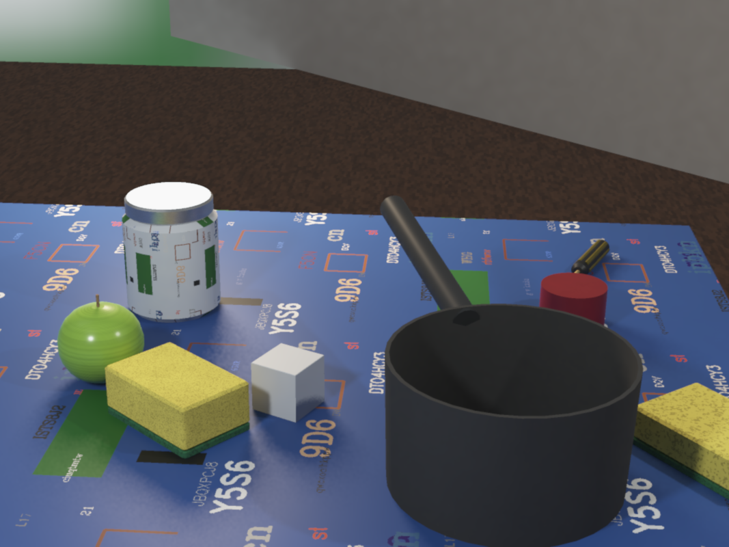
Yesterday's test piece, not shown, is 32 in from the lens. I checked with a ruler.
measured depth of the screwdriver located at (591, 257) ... 46.3 in
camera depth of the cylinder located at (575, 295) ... 40.8 in
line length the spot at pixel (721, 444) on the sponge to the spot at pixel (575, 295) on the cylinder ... 9.7 in
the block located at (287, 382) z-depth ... 35.1 in
